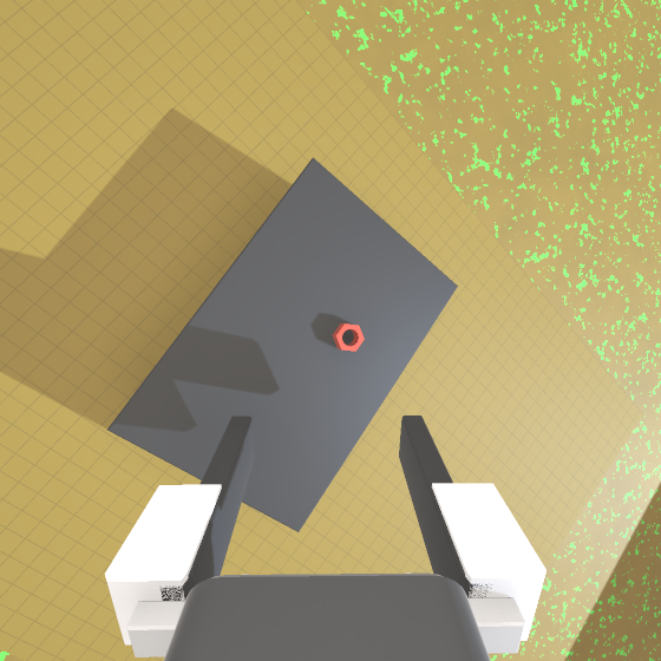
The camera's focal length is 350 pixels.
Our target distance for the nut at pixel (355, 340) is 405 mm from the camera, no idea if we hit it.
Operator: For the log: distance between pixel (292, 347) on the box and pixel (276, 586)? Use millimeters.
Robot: 110
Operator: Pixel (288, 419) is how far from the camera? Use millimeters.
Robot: 169
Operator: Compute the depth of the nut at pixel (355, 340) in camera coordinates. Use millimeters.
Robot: 173
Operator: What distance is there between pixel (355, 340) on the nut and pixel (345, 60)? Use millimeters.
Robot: 175
